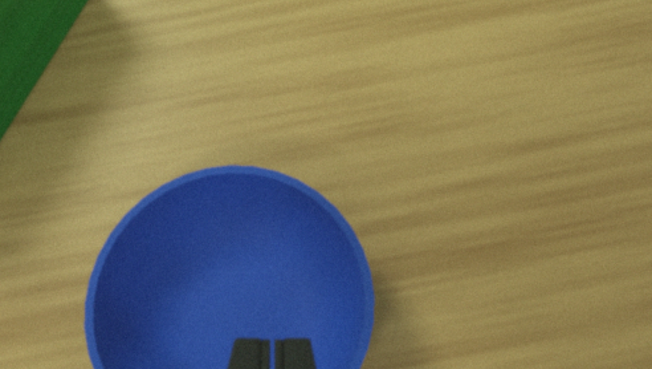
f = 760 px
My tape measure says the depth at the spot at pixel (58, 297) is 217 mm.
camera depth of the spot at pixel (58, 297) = 217 mm
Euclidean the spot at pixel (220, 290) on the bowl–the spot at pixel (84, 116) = 74 mm
